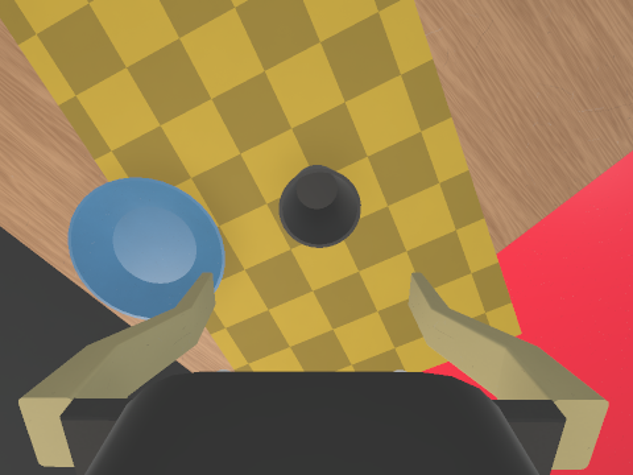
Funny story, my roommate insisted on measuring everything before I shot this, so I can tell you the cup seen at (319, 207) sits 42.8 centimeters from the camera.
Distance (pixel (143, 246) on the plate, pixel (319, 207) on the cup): 20.9 centimeters
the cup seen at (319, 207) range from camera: 42.8 centimeters
